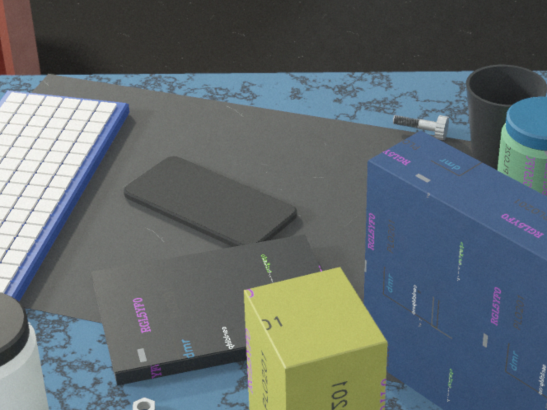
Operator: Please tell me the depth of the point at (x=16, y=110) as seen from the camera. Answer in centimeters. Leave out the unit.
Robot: 131.2
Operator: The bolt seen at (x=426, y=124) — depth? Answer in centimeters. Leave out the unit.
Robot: 127.6
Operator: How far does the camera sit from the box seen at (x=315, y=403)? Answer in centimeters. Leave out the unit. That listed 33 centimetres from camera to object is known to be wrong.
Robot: 76.4
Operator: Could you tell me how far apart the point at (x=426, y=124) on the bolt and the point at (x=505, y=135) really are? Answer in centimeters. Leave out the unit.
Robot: 14.9
